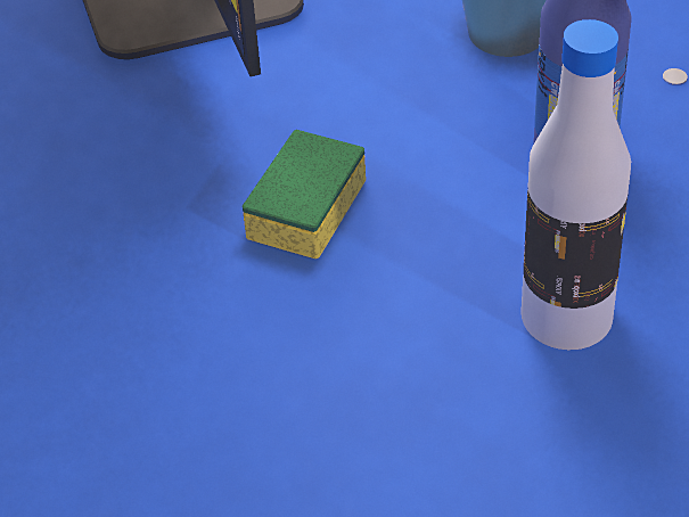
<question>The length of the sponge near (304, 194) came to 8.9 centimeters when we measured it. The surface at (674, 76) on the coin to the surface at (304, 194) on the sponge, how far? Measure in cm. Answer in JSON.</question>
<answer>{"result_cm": 31.9}</answer>
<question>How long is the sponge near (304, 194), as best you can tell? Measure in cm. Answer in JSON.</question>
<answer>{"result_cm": 8.9}</answer>
